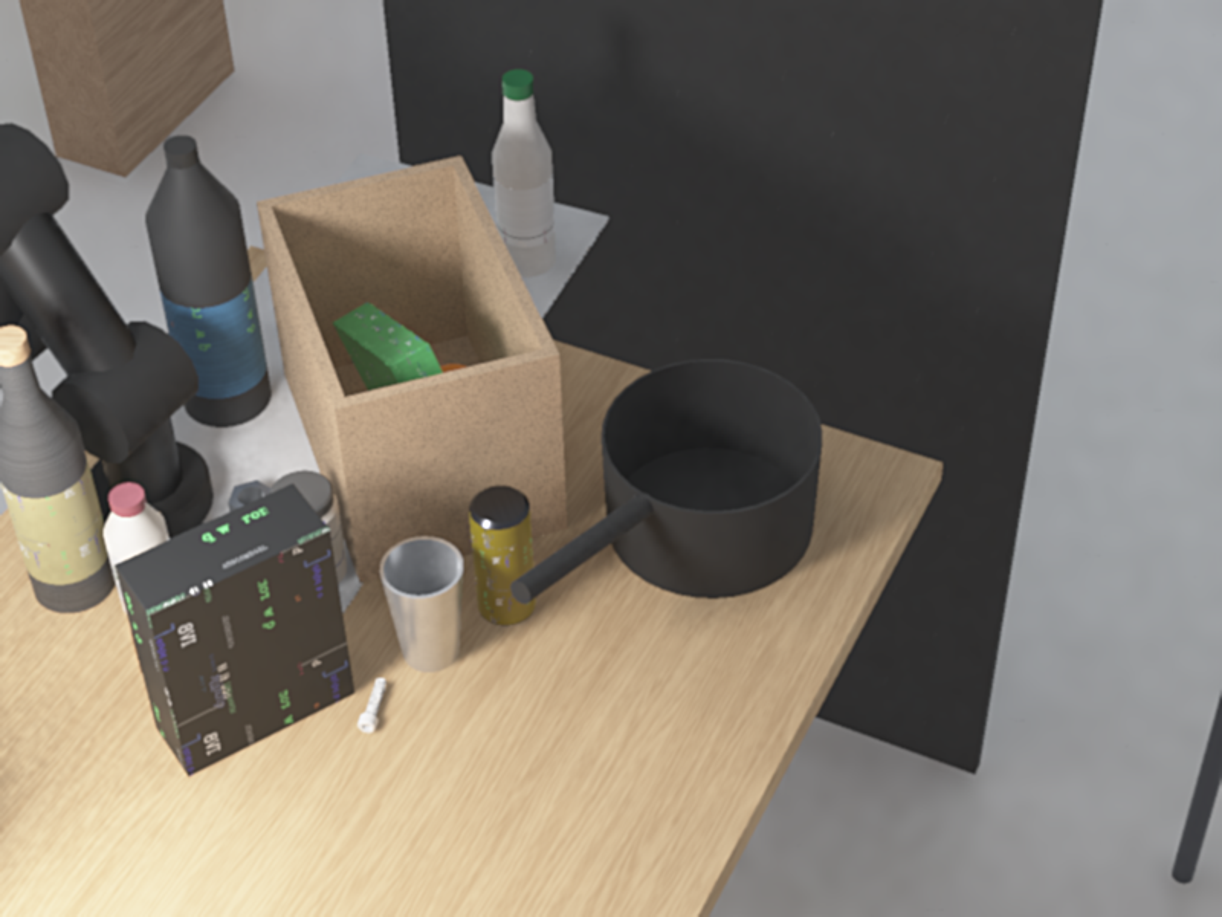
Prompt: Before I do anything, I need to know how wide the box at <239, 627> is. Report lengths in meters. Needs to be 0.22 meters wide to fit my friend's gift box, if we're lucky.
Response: 0.18 meters

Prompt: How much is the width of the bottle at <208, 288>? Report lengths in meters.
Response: 0.09 meters

